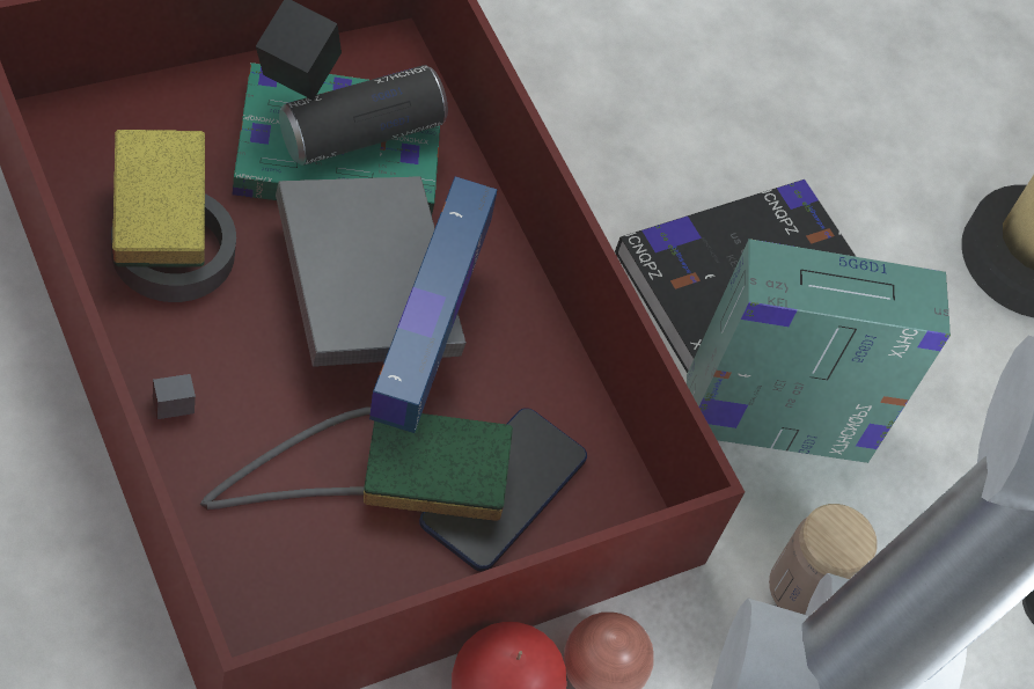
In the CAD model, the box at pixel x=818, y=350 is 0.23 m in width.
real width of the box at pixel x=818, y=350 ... 0.23 m
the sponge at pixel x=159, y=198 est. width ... 0.09 m
